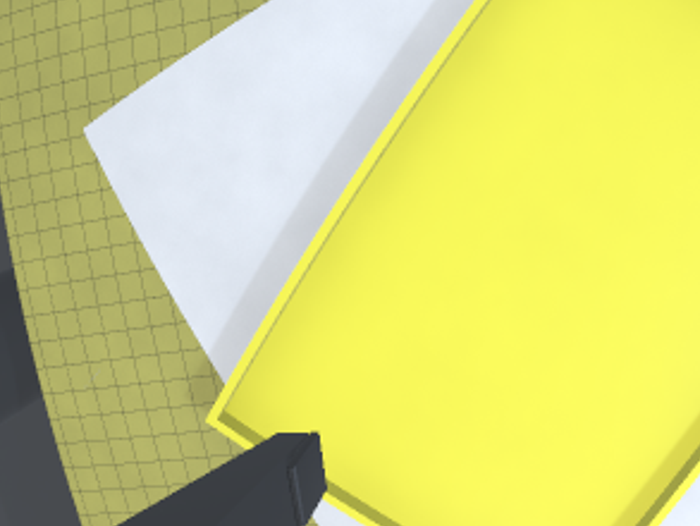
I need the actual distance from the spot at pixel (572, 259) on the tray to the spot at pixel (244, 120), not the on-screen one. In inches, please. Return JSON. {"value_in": 6.3}
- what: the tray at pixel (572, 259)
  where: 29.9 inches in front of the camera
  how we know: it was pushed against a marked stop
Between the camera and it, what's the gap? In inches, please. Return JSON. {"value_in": 29.9}
